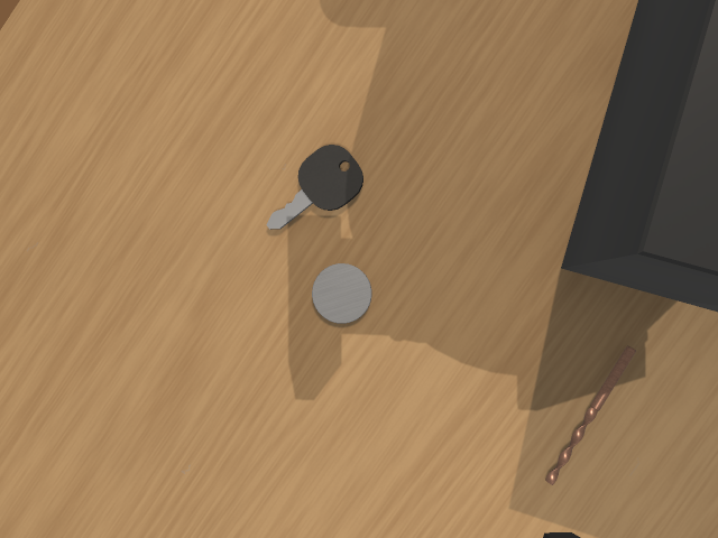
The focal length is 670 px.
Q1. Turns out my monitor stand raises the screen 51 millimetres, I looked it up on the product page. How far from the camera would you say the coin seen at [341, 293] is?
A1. 241 millimetres

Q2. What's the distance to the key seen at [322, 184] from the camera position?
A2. 242 millimetres

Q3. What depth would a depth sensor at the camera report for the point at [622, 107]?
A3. 208 millimetres

